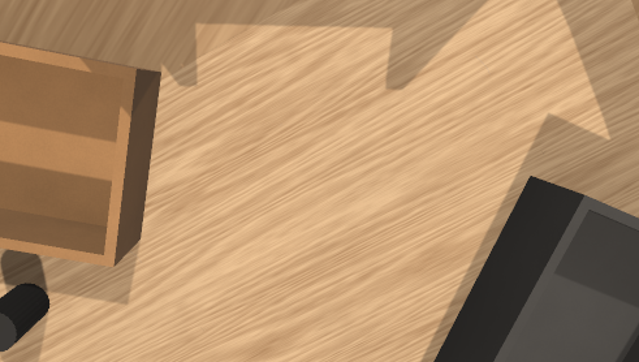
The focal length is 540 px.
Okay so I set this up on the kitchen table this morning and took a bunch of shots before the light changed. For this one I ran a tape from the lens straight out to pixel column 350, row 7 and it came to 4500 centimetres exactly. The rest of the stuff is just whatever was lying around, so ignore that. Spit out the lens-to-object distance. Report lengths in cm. That 4500 centimetres doesn't fit this picture. I'd estimate 22.2 centimetres.
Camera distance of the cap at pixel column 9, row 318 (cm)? 20.3 centimetres.
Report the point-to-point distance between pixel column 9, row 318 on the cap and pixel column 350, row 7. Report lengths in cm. 18.4 centimetres.
